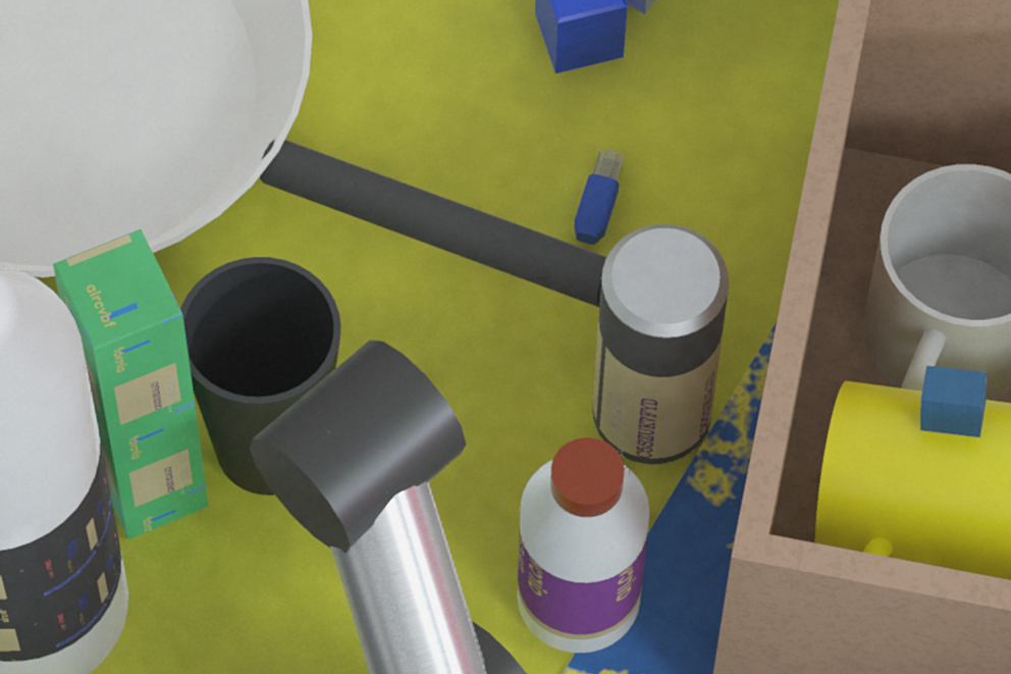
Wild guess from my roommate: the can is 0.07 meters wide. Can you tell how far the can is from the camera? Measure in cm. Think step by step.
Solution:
Actual span ≈ 5.2 cm
Opposite edges: (598, 340), (720, 349)
Span in the image = √((720 - 598)² + (349 - 340)²) = 122 px
Focal length ≈ 3930 px
Distance = focal length × actual span / span in the image = 3930 × 5.2 / 122 = 167.5 cm
